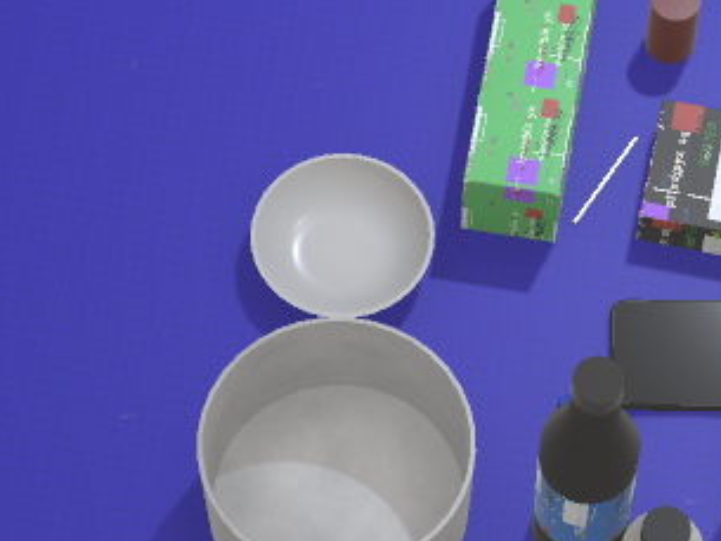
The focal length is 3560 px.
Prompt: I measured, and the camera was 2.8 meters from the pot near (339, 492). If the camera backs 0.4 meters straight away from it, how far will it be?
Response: Going by the figure you gave, it's 3.2 meters.

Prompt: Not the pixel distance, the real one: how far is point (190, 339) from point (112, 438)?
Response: The segment joining point (190, 339) and point (112, 438) has a length of 0.1 meters.

